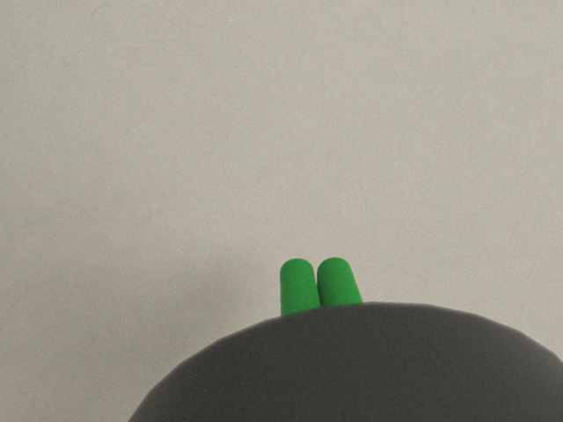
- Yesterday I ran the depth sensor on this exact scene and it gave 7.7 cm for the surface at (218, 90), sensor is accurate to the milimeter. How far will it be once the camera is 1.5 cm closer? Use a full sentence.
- That would be 6.2 cm.
